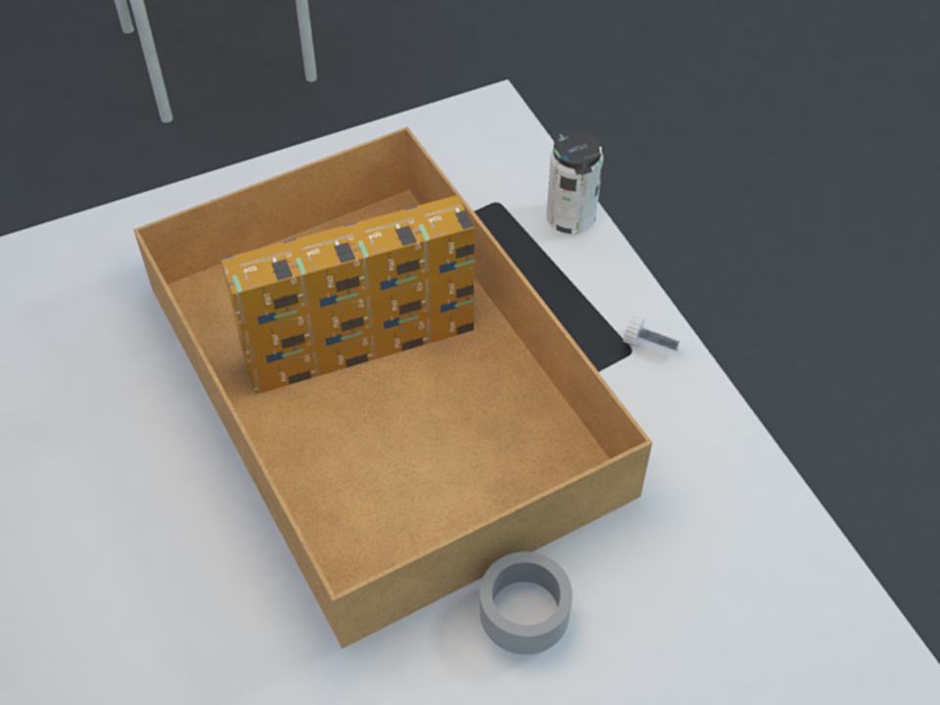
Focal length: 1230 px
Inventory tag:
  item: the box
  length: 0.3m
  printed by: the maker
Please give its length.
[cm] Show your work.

True span ~ 30.0 cm (your figure)
Answer: 30.0 cm
